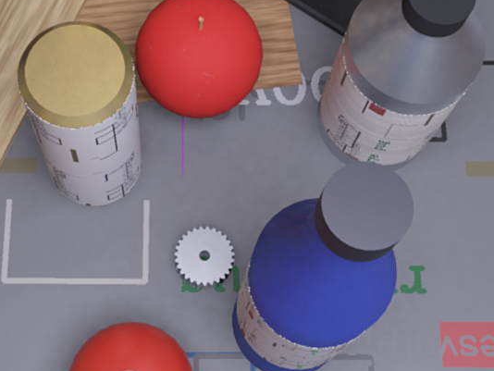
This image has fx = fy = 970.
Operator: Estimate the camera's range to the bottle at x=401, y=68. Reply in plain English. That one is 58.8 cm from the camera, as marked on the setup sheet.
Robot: That's 58.8 cm.
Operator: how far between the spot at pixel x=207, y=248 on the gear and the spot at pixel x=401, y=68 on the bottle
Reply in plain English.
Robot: I get 19.6 cm.
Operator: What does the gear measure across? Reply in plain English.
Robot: 4.1 cm wide.
